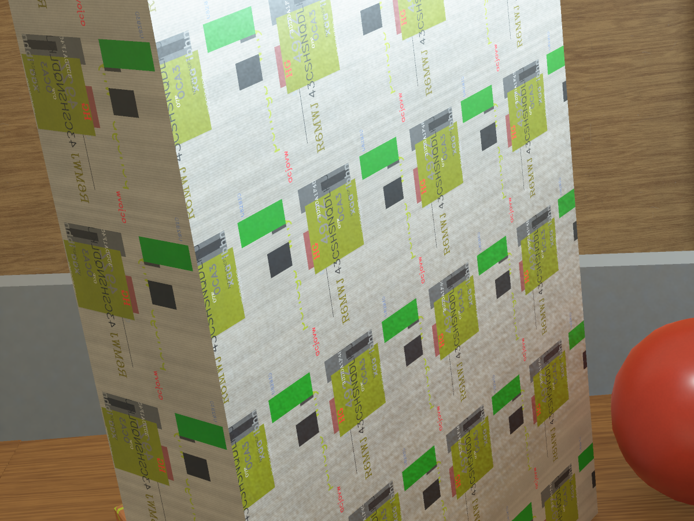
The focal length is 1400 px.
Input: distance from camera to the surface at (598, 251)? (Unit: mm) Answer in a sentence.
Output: The range from the camera to the surface at (598, 251) is 2949 millimetres.
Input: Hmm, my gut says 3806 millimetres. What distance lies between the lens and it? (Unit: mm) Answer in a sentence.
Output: The camera is separated from the surface at (598, 251) by 2949 millimetres.
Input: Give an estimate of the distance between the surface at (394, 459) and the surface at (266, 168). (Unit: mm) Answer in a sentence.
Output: Measured point to point, the surface at (394, 459) and the surface at (266, 168) are 119 millimetres apart.
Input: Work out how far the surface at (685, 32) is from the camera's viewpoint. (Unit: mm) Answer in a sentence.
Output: The distance between the lens and the surface at (685, 32) is 2756 millimetres.
